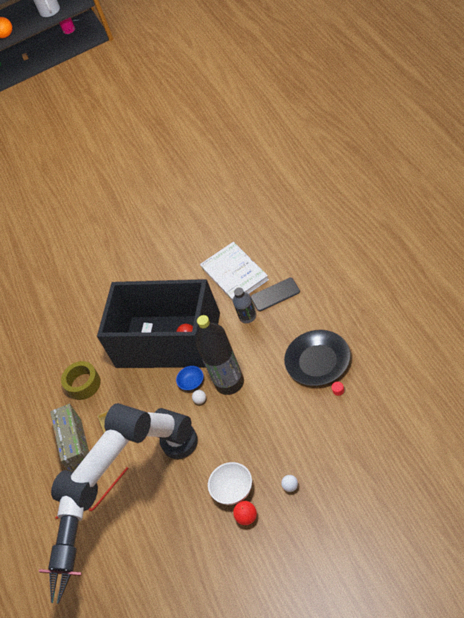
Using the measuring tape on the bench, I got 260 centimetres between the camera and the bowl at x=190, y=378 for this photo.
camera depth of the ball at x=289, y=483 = 229 centimetres
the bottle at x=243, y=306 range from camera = 261 centimetres
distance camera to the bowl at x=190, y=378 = 260 centimetres
